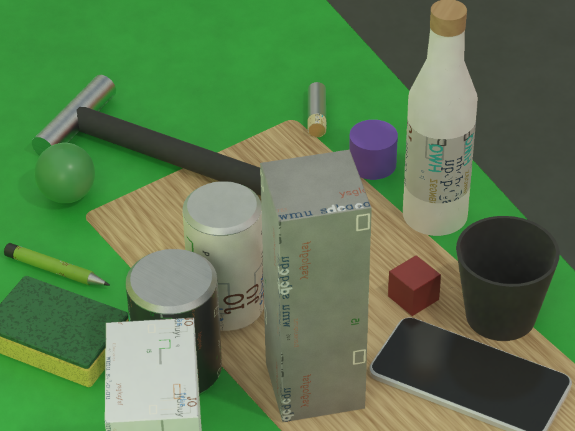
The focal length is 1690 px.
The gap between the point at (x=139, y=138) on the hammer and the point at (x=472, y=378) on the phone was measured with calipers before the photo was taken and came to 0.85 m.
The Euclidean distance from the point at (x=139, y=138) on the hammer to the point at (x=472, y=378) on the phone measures 0.85 m.
